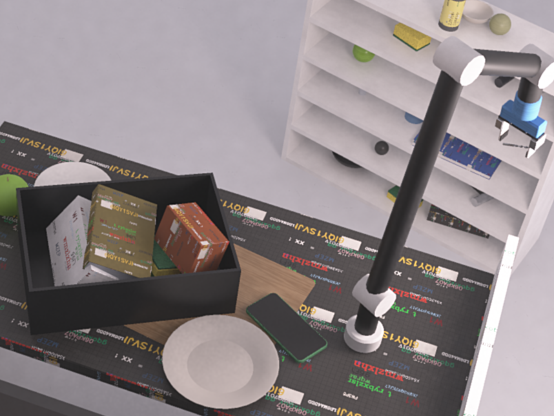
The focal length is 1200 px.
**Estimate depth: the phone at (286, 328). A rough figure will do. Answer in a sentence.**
I'd estimate 2.2 metres.

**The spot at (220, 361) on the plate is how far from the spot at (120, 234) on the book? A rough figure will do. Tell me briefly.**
Somewhere around 0.3 metres.

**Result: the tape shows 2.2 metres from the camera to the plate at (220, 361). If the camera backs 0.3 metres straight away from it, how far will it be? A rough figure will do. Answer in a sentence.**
That comes to 2.5 metres.

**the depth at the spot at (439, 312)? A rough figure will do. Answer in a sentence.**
It's 2.4 metres away.

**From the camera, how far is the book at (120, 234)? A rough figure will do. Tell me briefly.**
2.2 metres from the camera.

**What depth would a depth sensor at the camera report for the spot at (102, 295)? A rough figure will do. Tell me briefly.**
Depth: 2.2 metres.

